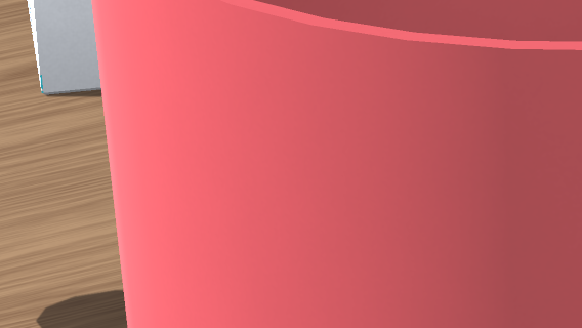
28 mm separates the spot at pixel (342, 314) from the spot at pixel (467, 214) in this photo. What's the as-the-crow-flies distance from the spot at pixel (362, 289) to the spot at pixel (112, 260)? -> 148 mm.
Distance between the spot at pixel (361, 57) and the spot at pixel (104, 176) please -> 200 mm.
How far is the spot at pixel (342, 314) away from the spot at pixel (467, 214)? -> 28 mm.
